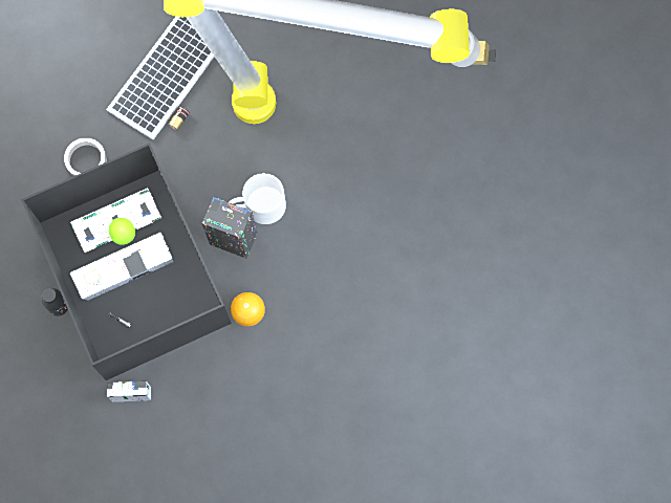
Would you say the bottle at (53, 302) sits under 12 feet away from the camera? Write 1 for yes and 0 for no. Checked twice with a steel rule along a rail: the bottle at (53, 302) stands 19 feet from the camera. 0
